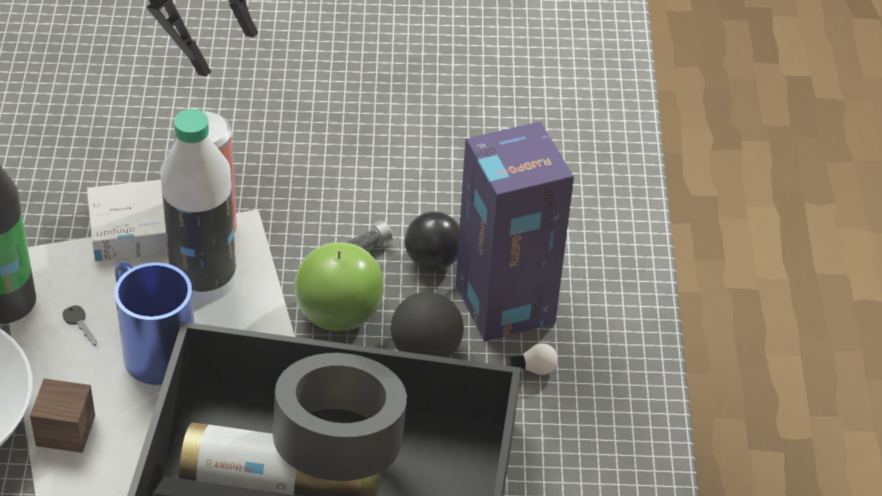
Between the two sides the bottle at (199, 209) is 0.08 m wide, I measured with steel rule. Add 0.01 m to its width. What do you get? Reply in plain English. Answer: Going by the figure you gave, it's 0.09 m.
